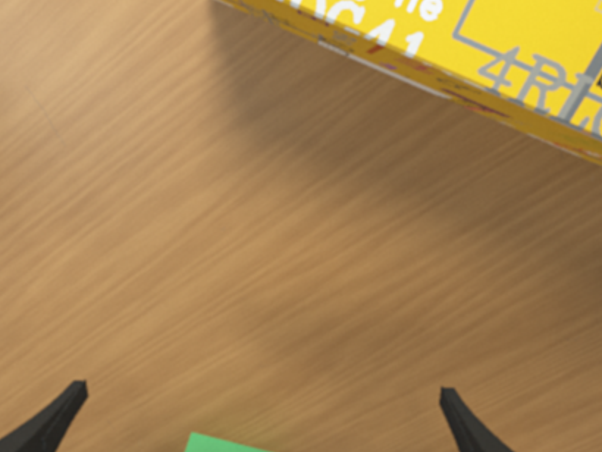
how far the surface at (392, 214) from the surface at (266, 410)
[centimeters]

~10.6 cm

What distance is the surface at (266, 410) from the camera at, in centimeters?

~19.7 cm

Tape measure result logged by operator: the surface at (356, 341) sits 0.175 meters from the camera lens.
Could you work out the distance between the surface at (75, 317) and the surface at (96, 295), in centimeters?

~1.5 cm

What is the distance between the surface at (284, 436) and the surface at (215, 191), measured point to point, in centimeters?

~11.3 cm

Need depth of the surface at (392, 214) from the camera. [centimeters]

~15.8 cm

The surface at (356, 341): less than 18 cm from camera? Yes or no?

yes

